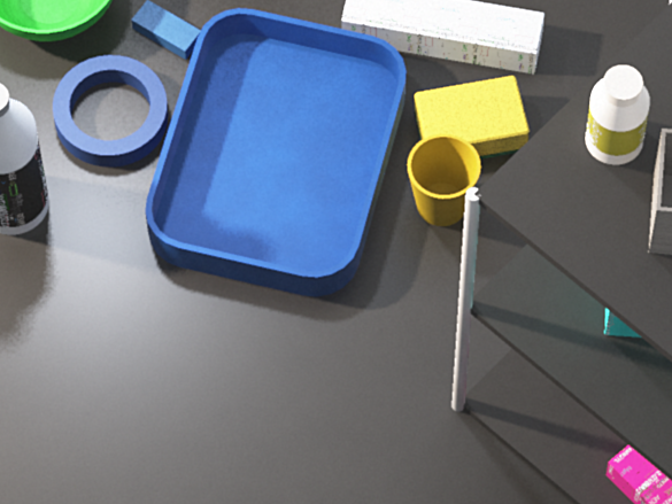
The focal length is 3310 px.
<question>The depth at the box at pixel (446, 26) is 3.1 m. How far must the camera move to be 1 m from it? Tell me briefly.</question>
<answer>Going by the figure you gave, it's 2.1 m.</answer>
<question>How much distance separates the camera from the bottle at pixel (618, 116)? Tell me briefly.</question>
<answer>That's 2.55 m.</answer>
